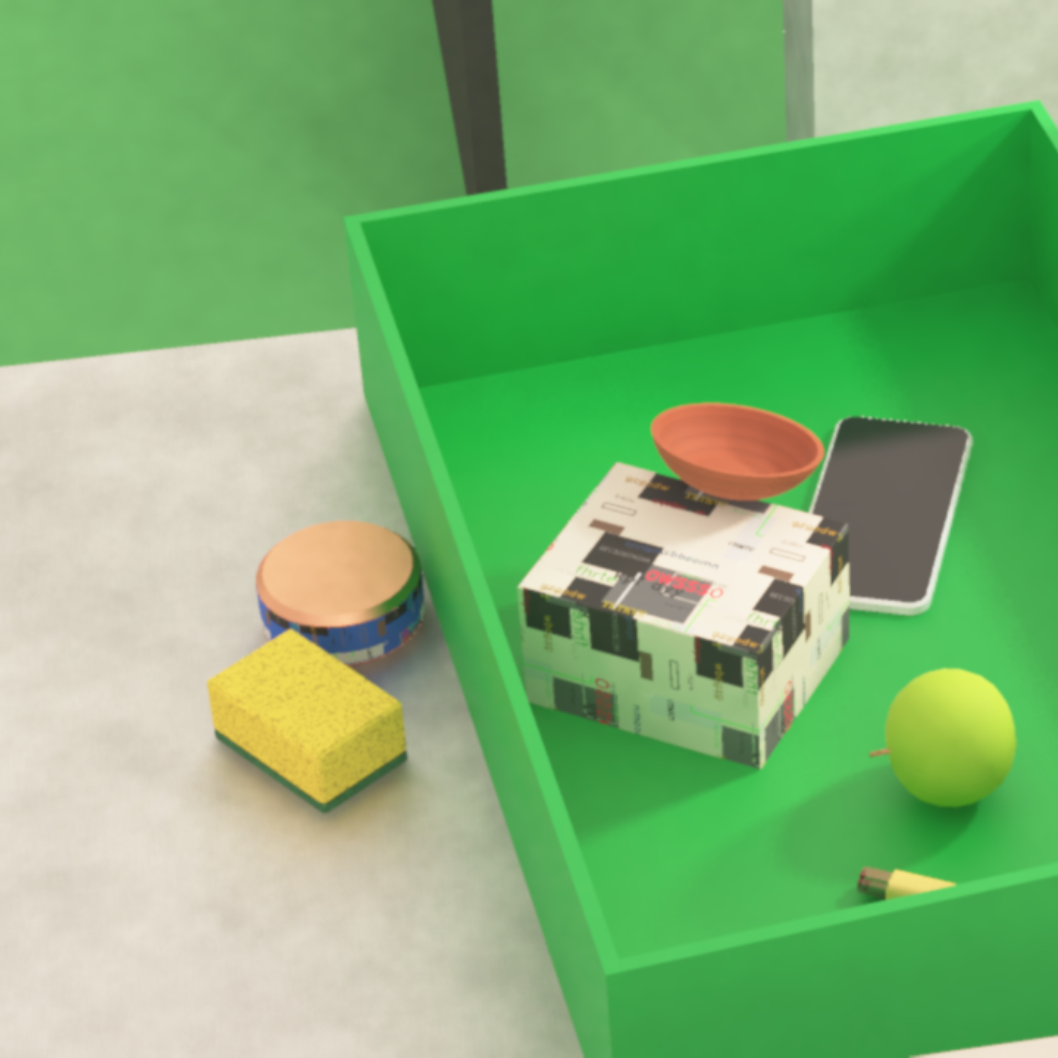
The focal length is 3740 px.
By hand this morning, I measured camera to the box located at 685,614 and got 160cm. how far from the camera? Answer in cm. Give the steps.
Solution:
Distance from the camera ≈ 160.0 cm (your figure)
No estimate is needed, so the answer is 160.0 cm.
